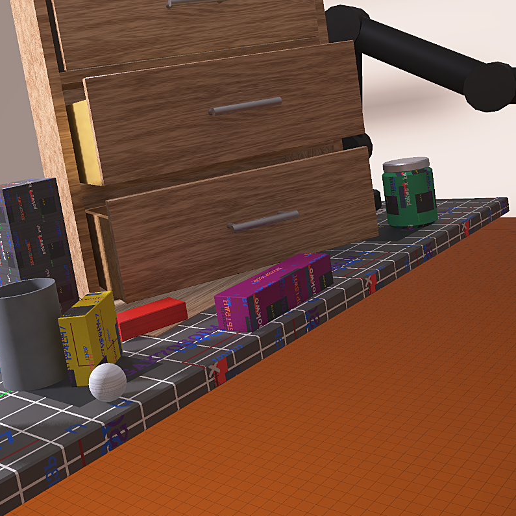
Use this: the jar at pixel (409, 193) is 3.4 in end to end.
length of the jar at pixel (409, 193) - 3.4 in.
